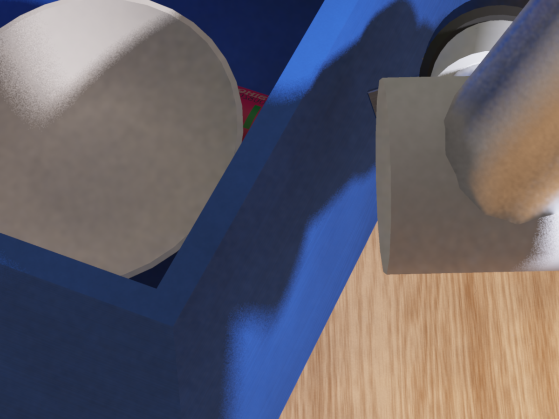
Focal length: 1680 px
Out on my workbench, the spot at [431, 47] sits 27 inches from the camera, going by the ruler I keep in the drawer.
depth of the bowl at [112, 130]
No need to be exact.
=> 35 inches
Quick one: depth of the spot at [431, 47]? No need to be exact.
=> 27 inches
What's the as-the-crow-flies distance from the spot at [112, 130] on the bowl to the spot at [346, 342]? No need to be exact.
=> 7 inches
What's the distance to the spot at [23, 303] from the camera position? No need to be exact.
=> 26 inches
